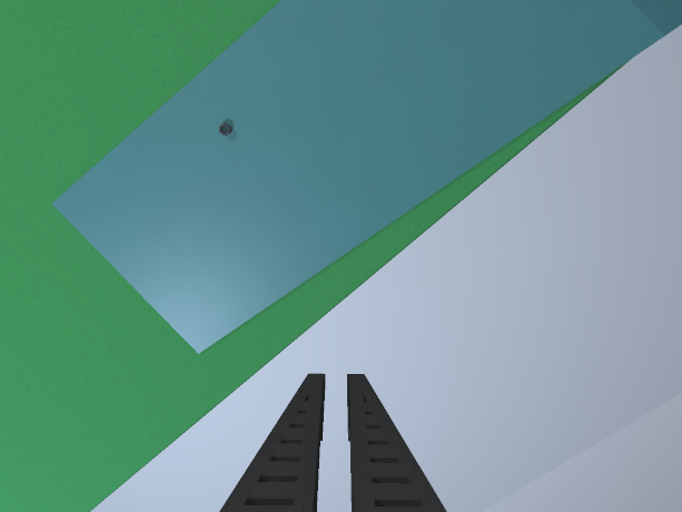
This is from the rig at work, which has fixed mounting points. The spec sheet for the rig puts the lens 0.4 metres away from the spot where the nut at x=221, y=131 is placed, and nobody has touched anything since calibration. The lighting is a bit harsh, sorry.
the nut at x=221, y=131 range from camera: 0.4 metres.
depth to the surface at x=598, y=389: 1.56 metres.
